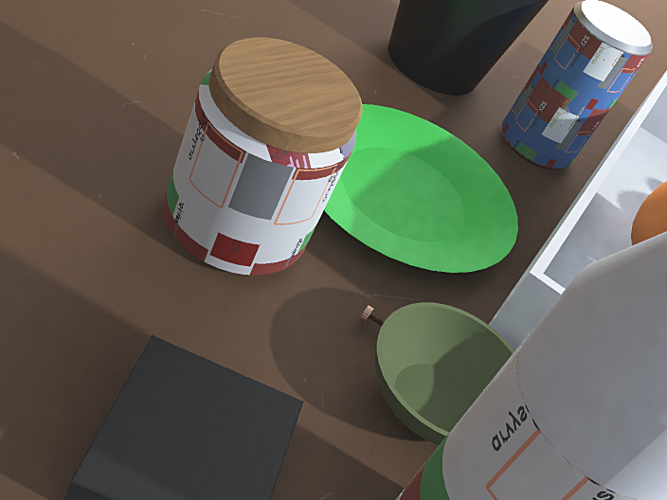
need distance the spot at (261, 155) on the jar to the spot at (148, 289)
approximately 9.9 cm
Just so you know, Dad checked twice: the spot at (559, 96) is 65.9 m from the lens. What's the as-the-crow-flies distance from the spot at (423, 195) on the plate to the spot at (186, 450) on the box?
approximately 28.8 cm
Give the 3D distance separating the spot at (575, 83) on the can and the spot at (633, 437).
approximately 42.8 cm
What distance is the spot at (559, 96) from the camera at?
It looks closer to 65.9 cm, so I'd double-check that 65.9 m.
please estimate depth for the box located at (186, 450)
approximately 38.8 cm
